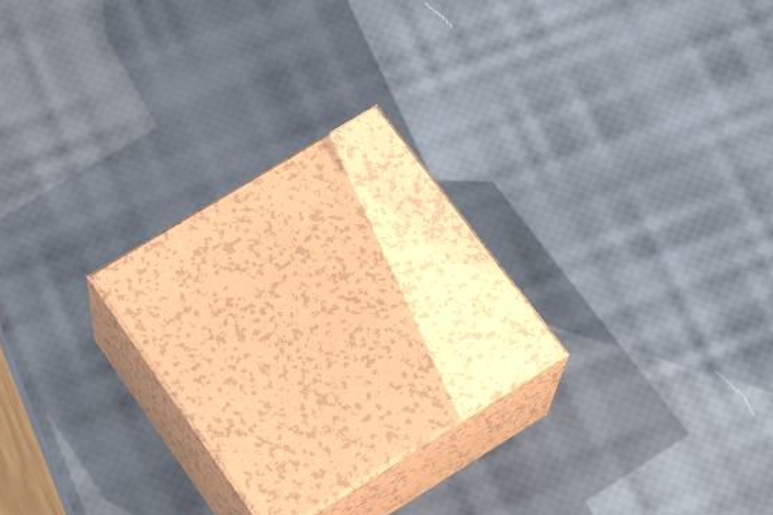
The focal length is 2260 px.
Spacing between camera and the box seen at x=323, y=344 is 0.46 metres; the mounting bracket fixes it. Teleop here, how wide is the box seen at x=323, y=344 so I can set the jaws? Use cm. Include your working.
Distance ≈ 46.0 cm (your figure)
Edges: (165, 441), (481, 241)
Apparent size = √((481 - 165)² + (441 - 241)²) = 374 px
Actual size = distance · apparent size / focal length = 46.0 · 374 / 2260 = 7.6 cm
